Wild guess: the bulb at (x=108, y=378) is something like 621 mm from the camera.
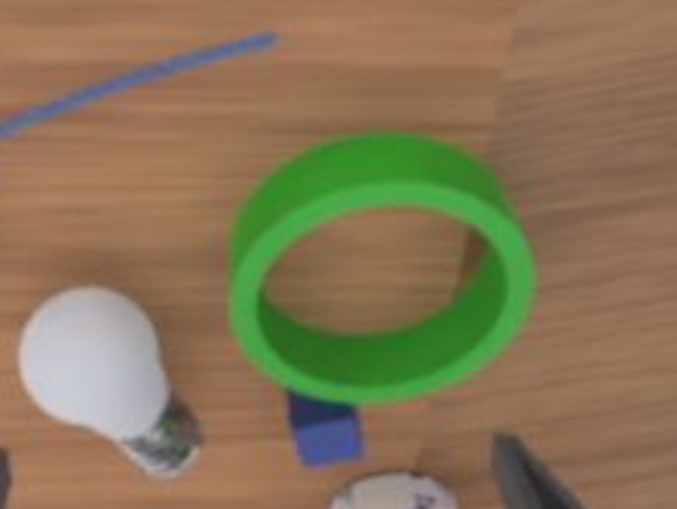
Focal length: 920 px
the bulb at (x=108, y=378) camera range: 268 mm.
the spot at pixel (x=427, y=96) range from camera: 263 mm.
